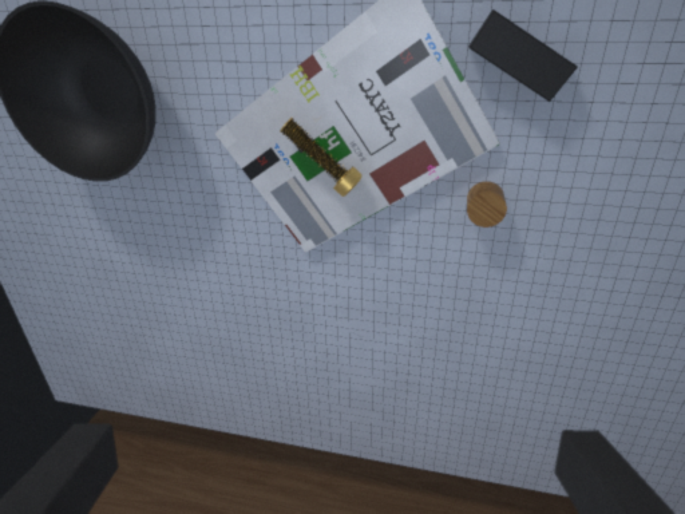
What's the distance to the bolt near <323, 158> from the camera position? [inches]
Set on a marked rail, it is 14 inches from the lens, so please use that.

14 inches from the camera.

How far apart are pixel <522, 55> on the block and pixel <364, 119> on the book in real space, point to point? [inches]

4.7 inches

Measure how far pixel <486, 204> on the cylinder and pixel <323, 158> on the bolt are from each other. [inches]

5.2 inches

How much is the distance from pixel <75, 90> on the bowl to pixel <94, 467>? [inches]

It comes to 16.2 inches.

